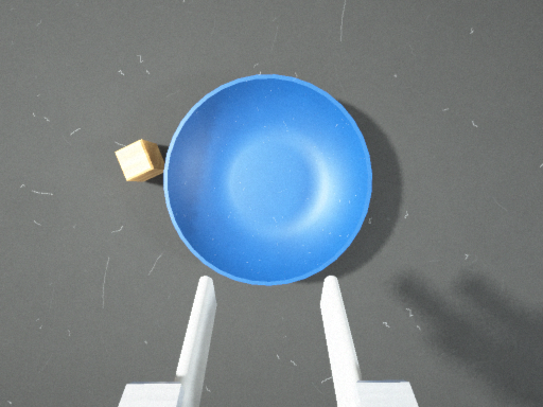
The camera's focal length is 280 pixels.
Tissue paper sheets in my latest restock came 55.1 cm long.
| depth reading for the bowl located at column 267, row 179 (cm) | 24.3 |
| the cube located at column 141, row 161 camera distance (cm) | 23.3 |
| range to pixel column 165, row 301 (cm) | 26.4 |
